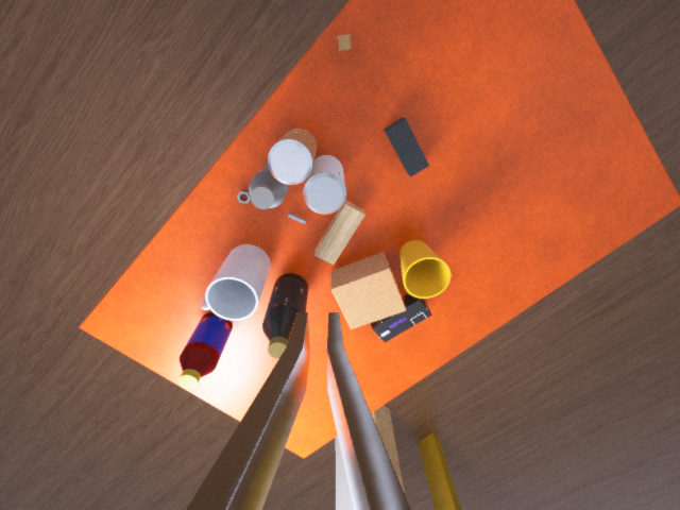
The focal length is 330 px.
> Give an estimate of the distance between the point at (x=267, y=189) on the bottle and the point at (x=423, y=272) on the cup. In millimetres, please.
307 mm
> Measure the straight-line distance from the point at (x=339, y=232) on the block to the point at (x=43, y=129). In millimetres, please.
1397 mm
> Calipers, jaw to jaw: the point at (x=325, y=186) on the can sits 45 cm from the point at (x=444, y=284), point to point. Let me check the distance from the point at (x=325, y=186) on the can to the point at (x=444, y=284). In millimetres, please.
450 mm
